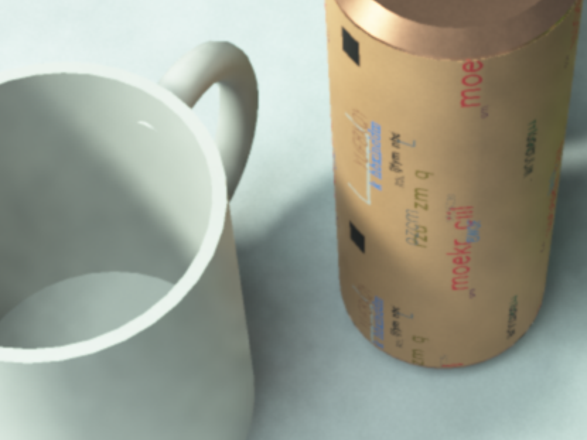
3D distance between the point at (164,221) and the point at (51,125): 1.7 inches
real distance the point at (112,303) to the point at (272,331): 1.7 inches
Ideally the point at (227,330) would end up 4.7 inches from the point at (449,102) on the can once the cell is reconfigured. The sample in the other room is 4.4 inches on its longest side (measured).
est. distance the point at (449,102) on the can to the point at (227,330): 3.1 inches
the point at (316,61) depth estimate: 19.9 inches
